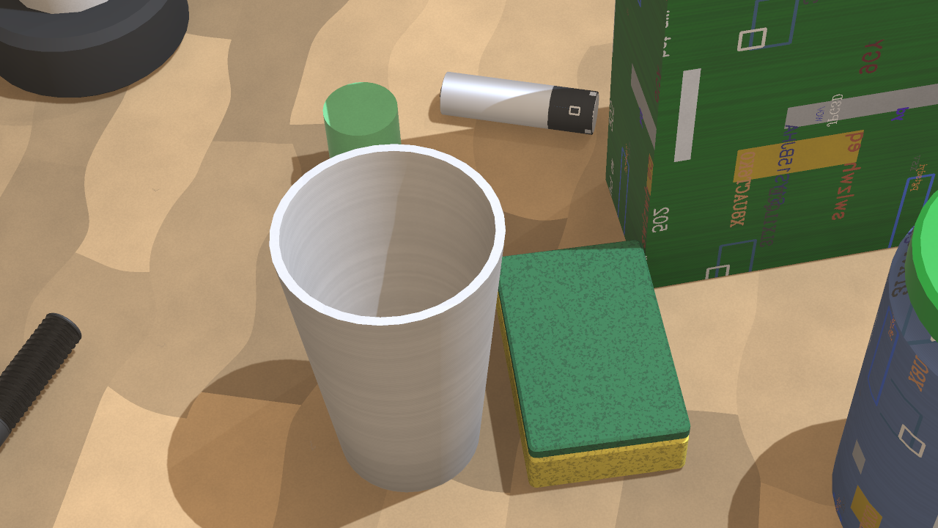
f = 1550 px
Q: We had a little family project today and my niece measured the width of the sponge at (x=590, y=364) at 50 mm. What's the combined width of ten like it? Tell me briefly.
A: That would be 500 mm.
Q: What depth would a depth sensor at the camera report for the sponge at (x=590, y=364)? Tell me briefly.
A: 475 mm from the camera.
